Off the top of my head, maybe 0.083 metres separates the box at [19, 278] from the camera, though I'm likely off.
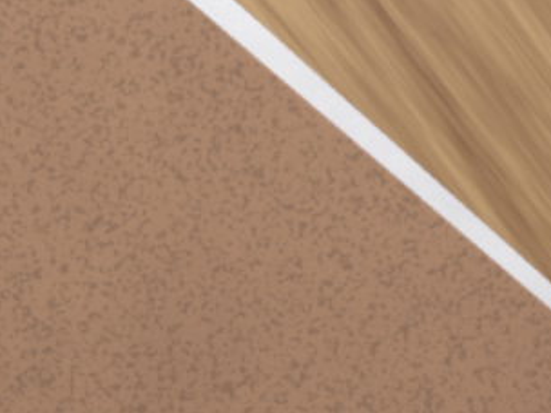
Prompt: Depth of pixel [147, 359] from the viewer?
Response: approximately 0.202 metres

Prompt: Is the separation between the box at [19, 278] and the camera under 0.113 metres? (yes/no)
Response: no

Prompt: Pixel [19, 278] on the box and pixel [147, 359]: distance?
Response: approximately 0.031 metres

